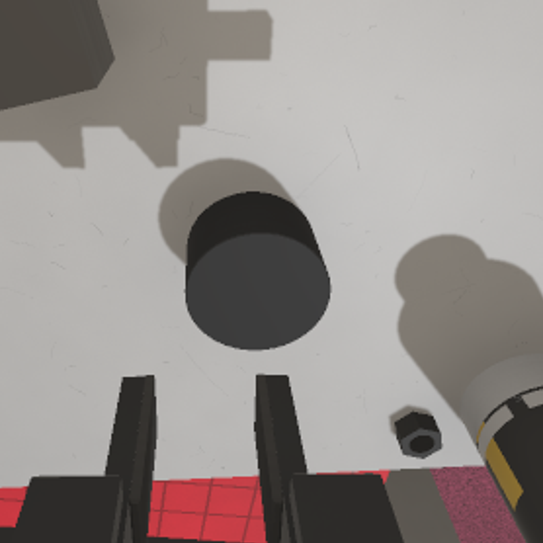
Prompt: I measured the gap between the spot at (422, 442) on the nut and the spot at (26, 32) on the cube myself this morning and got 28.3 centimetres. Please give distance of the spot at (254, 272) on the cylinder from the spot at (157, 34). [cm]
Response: 9.8

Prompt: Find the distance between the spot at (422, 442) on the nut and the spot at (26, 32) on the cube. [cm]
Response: 28.3

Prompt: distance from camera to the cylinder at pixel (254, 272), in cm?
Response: 20.8

